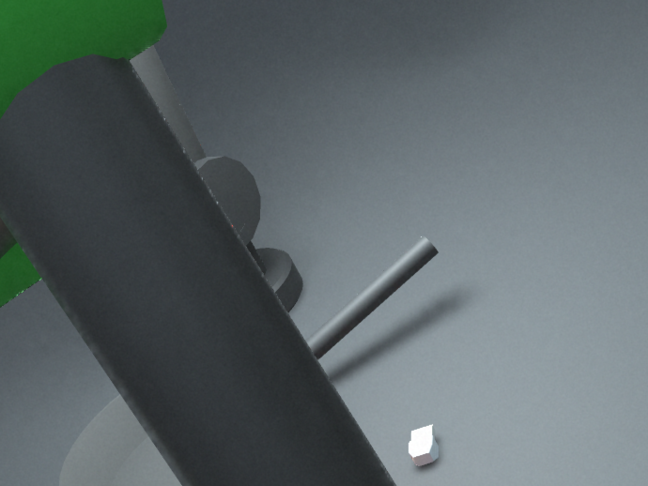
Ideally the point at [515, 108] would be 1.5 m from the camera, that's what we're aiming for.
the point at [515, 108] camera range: 1.773 m
